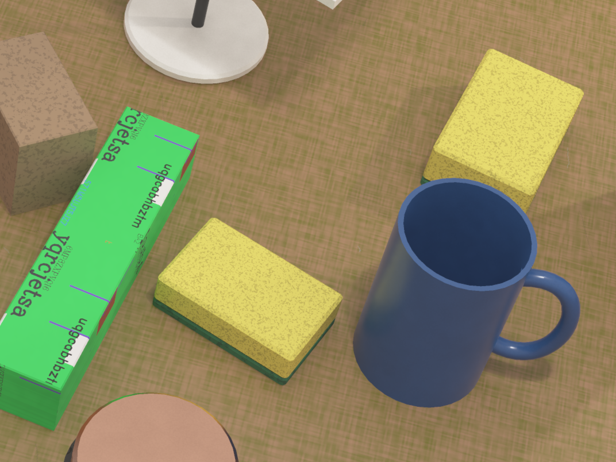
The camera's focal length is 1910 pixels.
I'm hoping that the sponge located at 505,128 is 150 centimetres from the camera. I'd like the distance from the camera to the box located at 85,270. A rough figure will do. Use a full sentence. The depth of the box located at 85,270 is 101 centimetres.
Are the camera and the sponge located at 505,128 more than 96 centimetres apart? yes
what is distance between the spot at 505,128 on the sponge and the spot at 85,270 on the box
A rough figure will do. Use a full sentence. Taking depth into account, the spot at 505,128 on the sponge and the spot at 85,270 on the box are 28 centimetres apart.
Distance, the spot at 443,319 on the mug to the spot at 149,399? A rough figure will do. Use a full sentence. As the crow flies, the spot at 443,319 on the mug to the spot at 149,399 is 17 centimetres.
